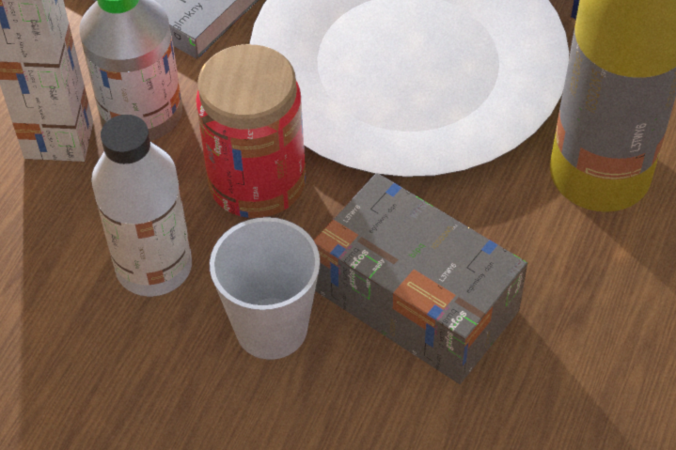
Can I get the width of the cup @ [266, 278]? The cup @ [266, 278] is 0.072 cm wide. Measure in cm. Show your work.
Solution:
0.072 cm can't be right, so I'll go by the picture.
Distance ≈ 89.3 cm
Opposite edges: (224, 305), (319, 266)
Size in pixels = √((319 - 224)² + (305 - 266)²) = 103 px
Focal length ≈ 1390 px
Physical size = distance · size in pixels / focal length = 89.3 · 103 / 1390 = 6.6 cm
